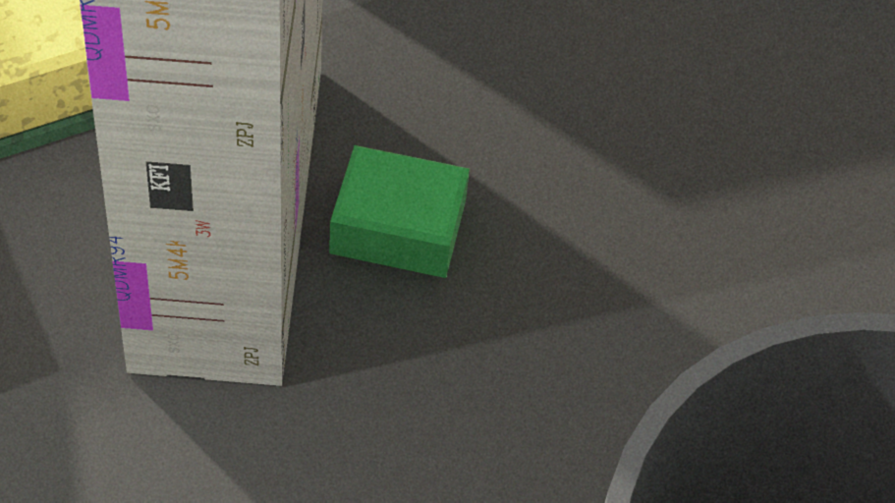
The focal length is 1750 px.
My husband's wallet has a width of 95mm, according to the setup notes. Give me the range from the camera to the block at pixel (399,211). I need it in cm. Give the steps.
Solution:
Actual span: about 2.7 cm
Edges: (338, 198), (459, 223)
Apparent span = sqrt((459 - 338)^2 + (223 - 198)^2) = 124 px
Depth = focal length * actual span / apparent span = 1750 * 2.7 / 124 = 38.1 cm
